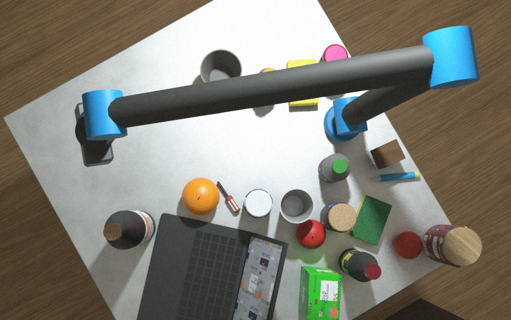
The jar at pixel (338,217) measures 0.06 m across.
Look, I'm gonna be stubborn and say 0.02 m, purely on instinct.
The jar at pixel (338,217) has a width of 0.06 m.
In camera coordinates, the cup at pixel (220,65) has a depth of 1.44 m.
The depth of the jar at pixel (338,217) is 1.3 m.
